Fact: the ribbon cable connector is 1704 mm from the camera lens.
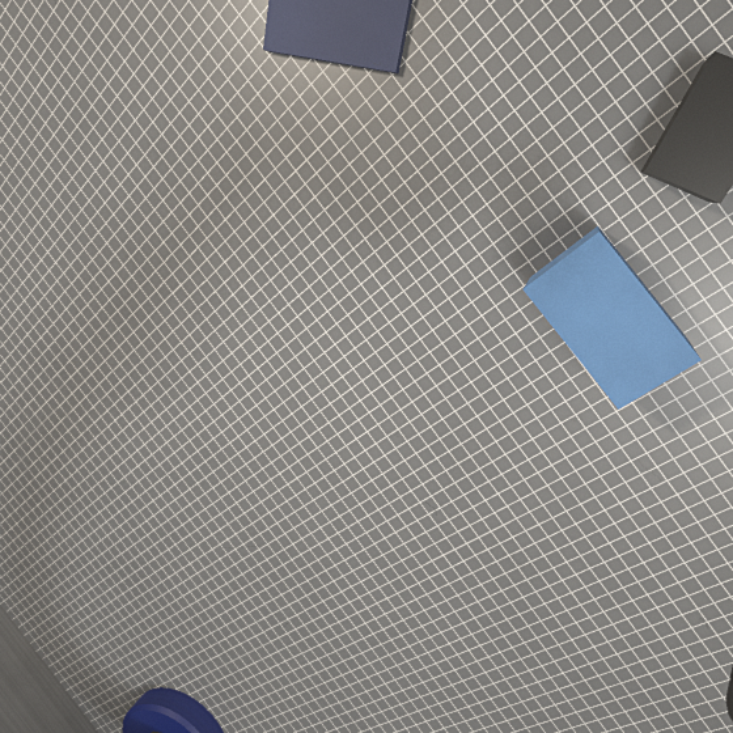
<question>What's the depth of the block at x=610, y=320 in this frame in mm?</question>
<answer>250</answer>
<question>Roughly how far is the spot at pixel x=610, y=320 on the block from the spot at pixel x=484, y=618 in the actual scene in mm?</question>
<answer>205</answer>
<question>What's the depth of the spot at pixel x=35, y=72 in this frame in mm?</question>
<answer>360</answer>
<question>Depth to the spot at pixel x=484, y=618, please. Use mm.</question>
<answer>358</answer>
